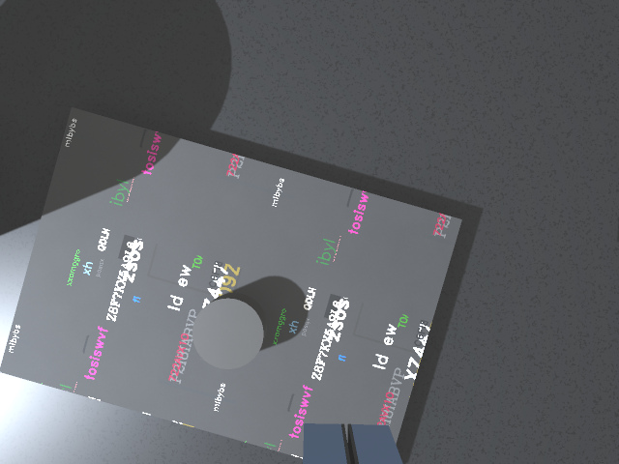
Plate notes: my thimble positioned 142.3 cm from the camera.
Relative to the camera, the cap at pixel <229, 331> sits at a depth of 16.9 cm.
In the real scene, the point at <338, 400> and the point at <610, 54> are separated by 20.4 cm, point to point.
